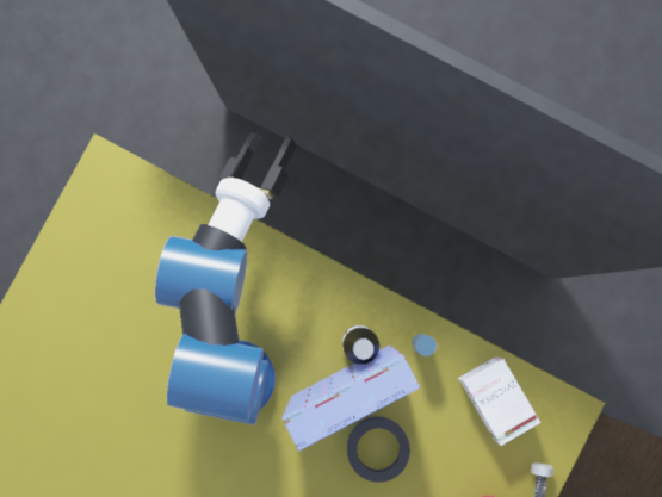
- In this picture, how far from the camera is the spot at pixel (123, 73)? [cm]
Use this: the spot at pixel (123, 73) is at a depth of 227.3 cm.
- 227.3 cm
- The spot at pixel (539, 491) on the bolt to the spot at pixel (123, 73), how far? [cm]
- 158.9 cm
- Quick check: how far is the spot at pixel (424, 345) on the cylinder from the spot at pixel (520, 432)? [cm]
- 21.6 cm
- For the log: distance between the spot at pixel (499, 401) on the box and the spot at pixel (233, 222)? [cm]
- 53.4 cm
